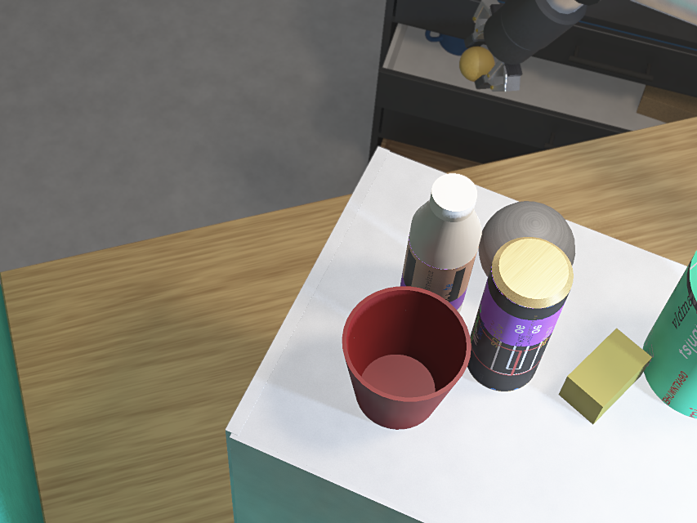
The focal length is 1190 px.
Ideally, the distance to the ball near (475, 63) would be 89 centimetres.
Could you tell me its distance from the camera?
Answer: 141.4 centimetres
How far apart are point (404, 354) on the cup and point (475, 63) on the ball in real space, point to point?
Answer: 63.5 centimetres
